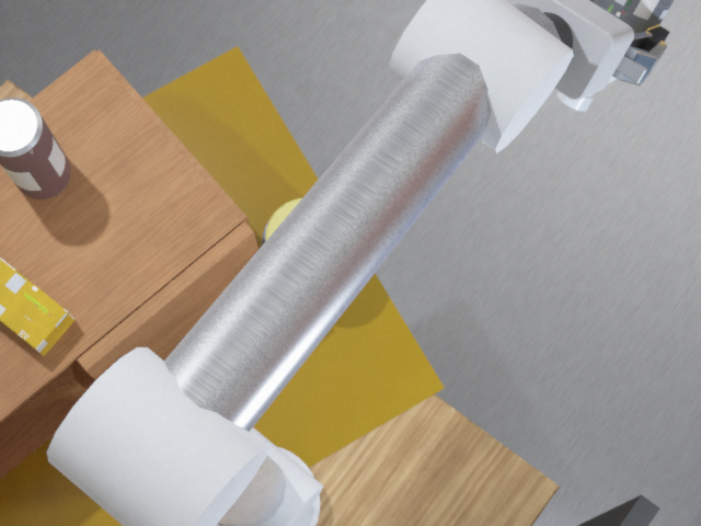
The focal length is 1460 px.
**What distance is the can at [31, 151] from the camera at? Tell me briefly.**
Measured from the camera, the can at [31, 151] is 1.234 m away.

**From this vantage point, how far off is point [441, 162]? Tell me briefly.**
Relative to the camera, point [441, 162] sits at a depth of 0.931 m.

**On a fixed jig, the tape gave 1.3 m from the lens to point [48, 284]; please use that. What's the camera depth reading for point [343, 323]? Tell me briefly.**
The distance between the lens and point [343, 323] is 1.466 m.

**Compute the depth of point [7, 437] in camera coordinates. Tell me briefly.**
The camera is separated from point [7, 437] by 1.433 m.

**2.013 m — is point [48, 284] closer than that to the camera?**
Yep

